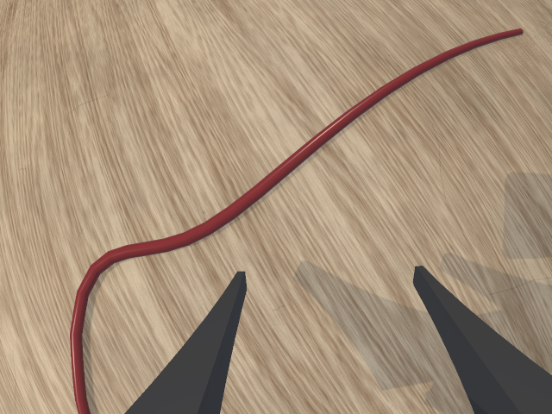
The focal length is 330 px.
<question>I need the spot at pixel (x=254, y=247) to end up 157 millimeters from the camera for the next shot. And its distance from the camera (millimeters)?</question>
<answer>Approx. 148 millimeters</answer>
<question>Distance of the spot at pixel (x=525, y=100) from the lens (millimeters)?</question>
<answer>Approx. 185 millimeters</answer>
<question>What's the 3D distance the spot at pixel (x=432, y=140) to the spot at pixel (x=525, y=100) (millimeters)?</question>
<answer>Approx. 105 millimeters</answer>
